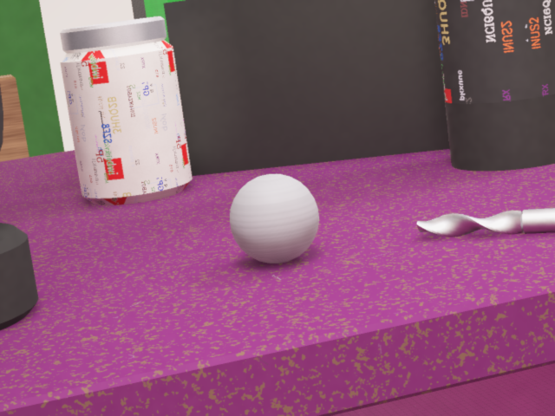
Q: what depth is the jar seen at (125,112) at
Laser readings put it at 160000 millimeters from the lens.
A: That 160000 millimeters doesn't fit this picture. I'd estimate 692 millimeters.
